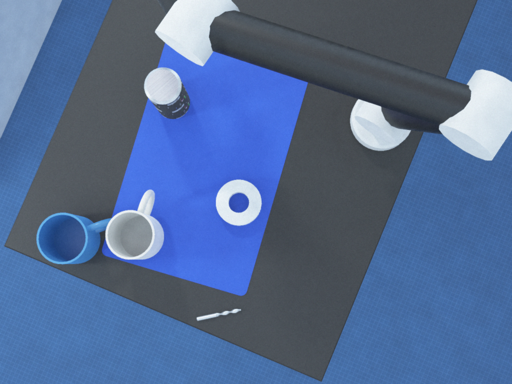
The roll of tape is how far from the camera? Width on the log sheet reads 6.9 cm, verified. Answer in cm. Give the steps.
Real span = 6.9 cm (as stated)
Edge pixels: (216, 202), (261, 202)
Span in pixels = 261 − 216 = 45 px
Focal length ≈ 850 px
Distance from the camera = focal length × real span ÷ span in pixels = 850 × 6.9 ÷ 45 = 130.3 cm
